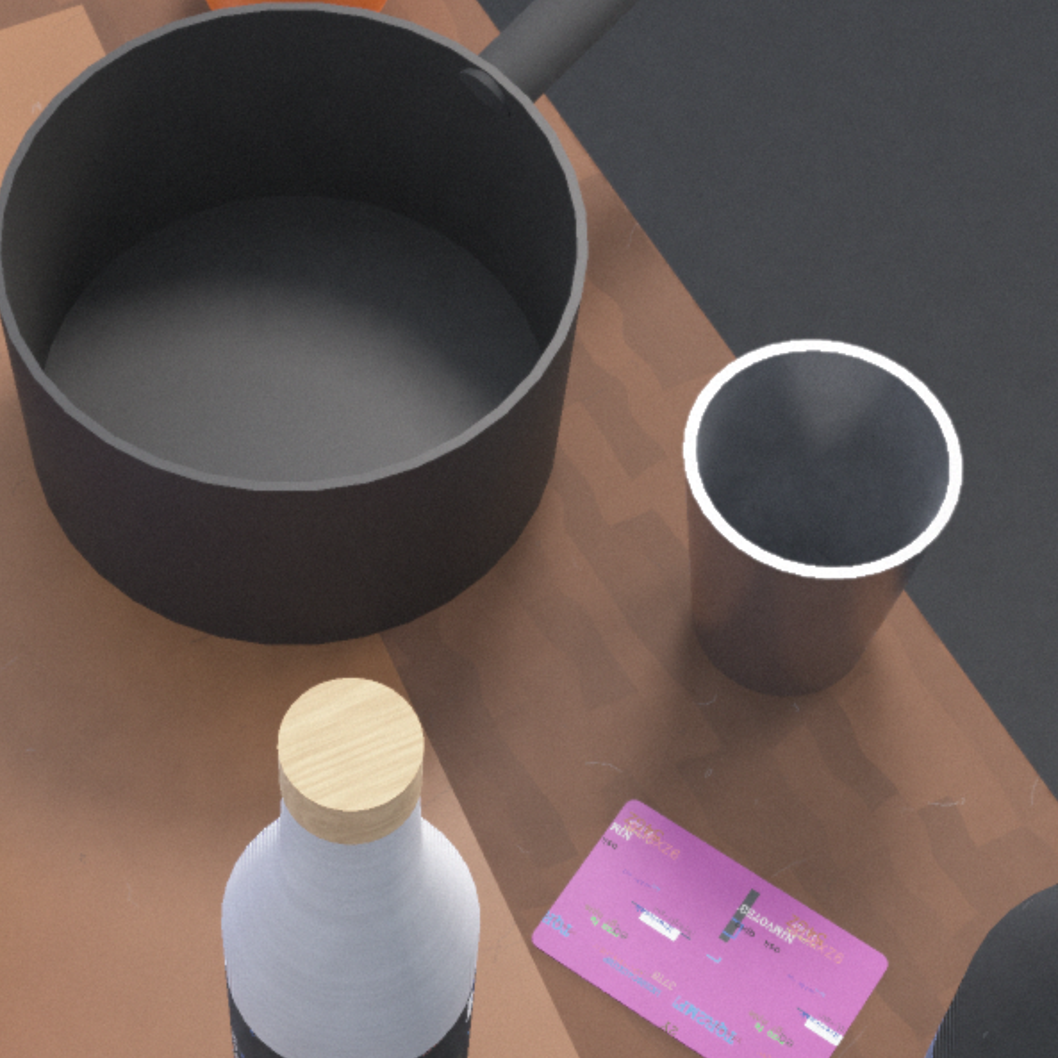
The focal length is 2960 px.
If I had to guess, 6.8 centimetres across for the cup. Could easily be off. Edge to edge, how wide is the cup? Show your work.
Distance ~ 80.6 cm
Edges: (686, 440), (907, 581)
Span in pixels = sqrt((907 - 686)**2 + (581 - 440)**2) = 262 px
Actual span = distance * span in pixels / focal length = 80.6 * 262 / 2960 = 7.1 cm
